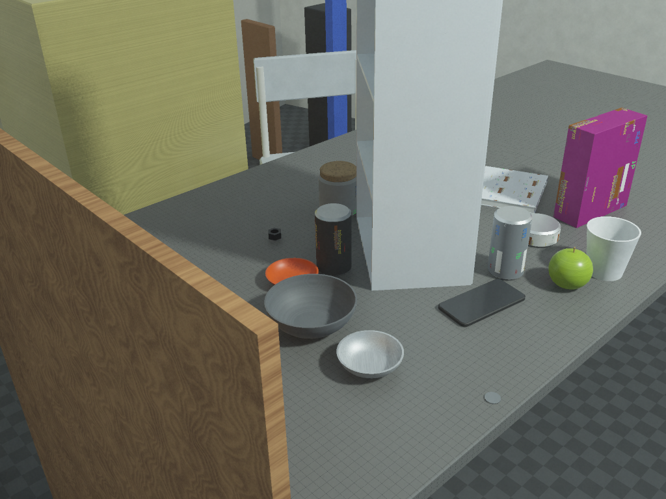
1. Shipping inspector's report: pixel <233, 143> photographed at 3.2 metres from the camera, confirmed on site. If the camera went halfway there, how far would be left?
1.6 metres.
